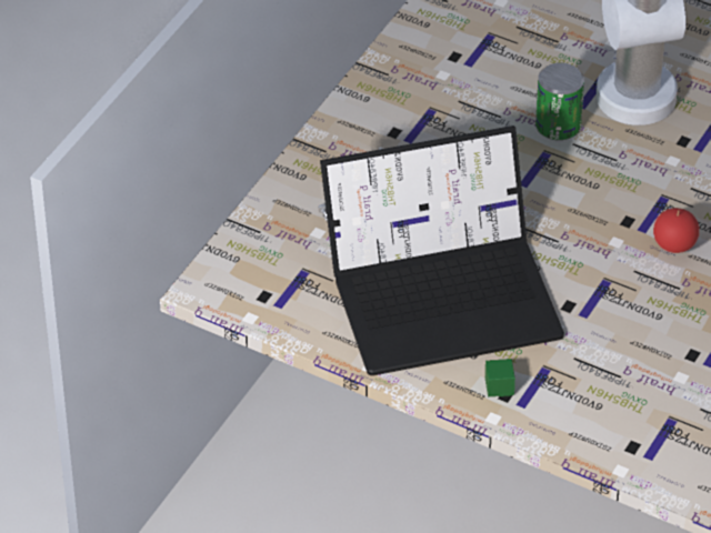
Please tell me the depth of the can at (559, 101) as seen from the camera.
4.92 m.
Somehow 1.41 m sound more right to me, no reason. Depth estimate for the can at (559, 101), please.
4.92 m.
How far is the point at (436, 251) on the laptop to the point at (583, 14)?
0.63 m.
